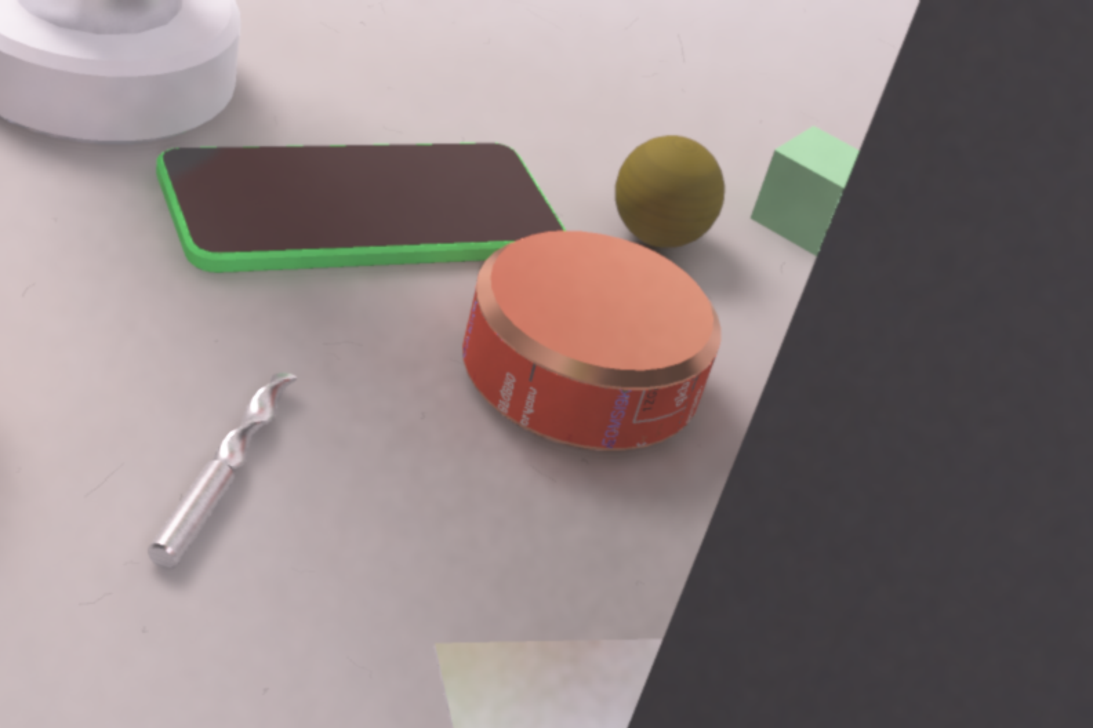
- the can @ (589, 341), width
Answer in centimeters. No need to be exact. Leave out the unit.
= 8
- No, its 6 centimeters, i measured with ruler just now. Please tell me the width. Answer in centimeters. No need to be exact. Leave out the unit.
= 6
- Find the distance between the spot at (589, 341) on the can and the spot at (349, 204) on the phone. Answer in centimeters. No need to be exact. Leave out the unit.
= 10
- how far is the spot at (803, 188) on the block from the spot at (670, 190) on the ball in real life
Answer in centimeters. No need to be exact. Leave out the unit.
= 5
